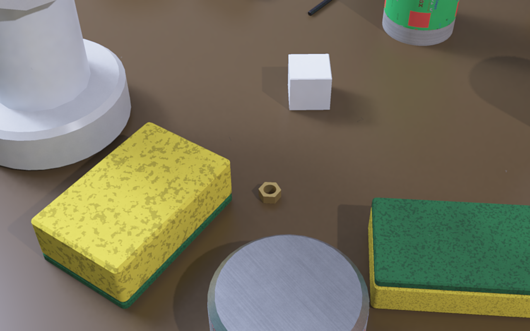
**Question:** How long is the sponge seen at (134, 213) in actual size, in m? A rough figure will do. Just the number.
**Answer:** 0.11

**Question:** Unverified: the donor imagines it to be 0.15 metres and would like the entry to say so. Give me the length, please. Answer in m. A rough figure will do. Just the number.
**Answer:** 0.11

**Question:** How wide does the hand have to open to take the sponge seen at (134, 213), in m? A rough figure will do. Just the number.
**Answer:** 0.07

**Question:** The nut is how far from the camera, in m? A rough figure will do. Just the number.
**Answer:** 0.47

